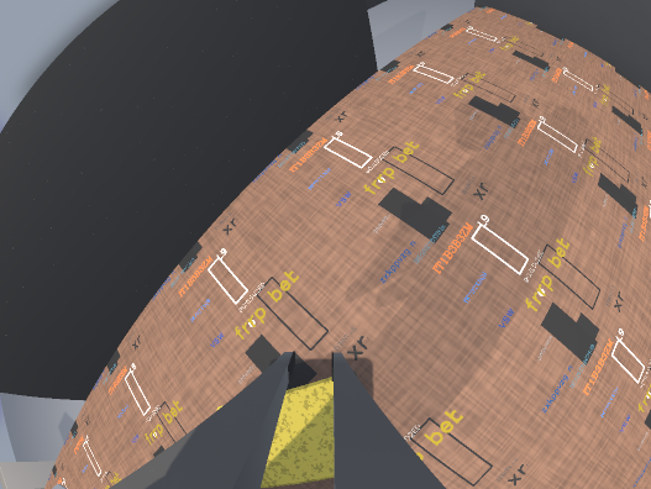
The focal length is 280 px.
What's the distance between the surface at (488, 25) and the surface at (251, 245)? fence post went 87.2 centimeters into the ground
I'd say 49.7 centimeters.
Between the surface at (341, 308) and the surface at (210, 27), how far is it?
It comes to 51.2 centimeters.
